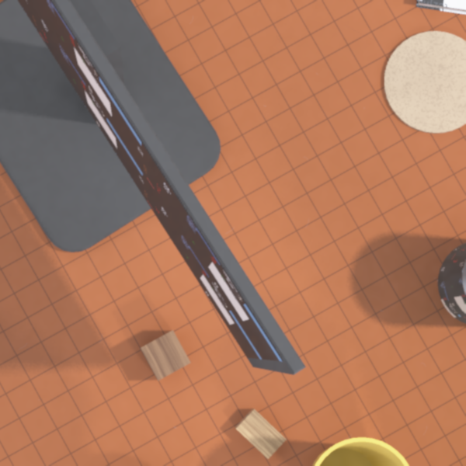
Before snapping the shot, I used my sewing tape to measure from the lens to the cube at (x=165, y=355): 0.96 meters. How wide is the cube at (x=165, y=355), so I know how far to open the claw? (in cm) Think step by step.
Depth ≈ 96.0 cm (as stated)
Endpoints: (149, 364), (181, 346)
Span in the image = √((181 − 149)² + (364 − 346)²) = 37 px
Focal length ≈ 1510 px
Physical span = depth × span in the image / focal length = 96.0 × 37 / 1510 = 2.4 cm
